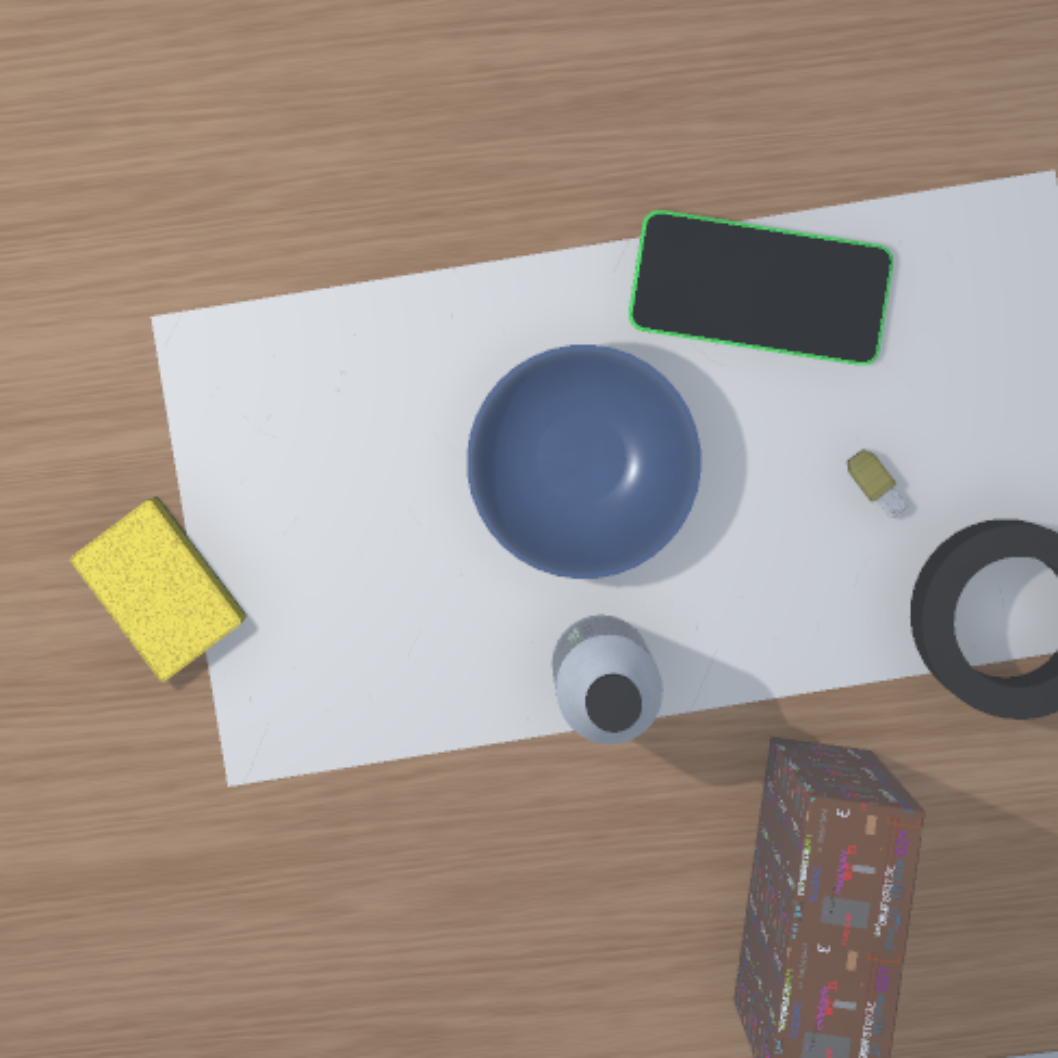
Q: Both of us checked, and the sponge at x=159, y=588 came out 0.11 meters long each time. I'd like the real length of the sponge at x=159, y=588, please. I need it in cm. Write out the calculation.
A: Physical span = 11.0 cm (as stated)
No estimate is needed, so the answer is 11.0 cm.
